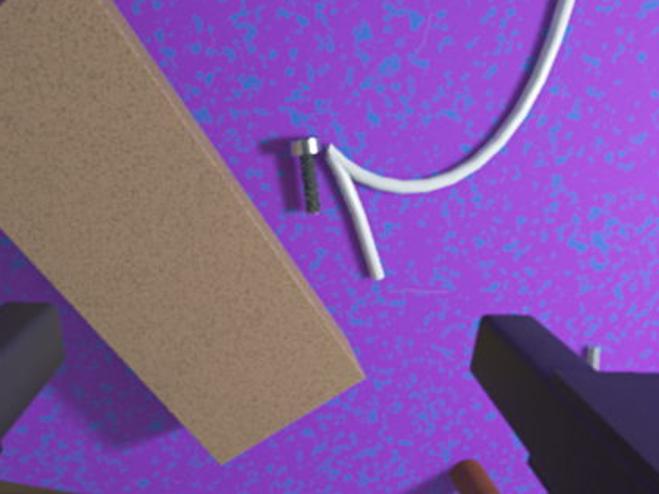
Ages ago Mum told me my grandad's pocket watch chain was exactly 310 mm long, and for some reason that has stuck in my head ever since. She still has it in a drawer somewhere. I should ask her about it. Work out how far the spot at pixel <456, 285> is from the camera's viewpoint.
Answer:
273 mm
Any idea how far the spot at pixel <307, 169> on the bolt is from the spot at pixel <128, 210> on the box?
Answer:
86 mm
